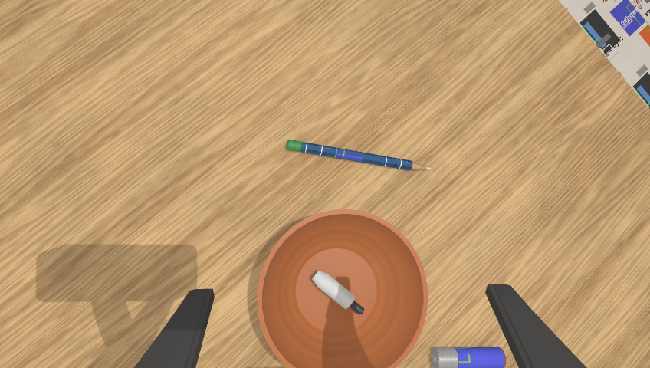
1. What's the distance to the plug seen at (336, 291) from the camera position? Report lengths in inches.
11.1
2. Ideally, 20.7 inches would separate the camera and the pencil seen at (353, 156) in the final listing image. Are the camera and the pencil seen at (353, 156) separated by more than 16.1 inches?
nope
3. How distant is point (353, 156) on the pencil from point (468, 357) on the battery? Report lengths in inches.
6.4
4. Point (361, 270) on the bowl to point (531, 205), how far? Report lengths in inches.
5.7
